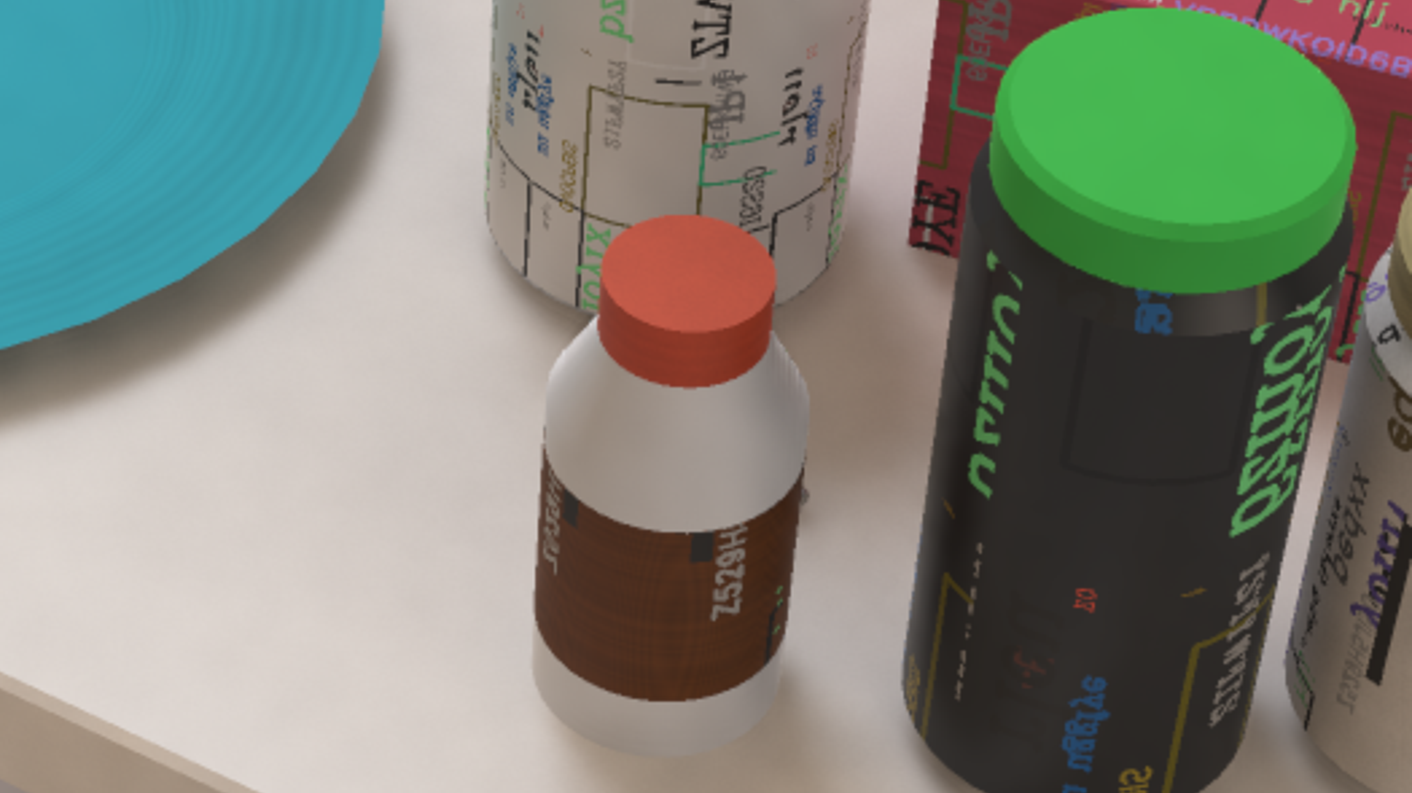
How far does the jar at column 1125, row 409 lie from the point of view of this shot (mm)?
739
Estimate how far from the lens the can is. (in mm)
844
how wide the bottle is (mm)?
45
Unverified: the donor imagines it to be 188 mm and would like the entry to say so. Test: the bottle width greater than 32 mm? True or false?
true
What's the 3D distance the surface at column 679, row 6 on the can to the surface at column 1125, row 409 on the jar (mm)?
147
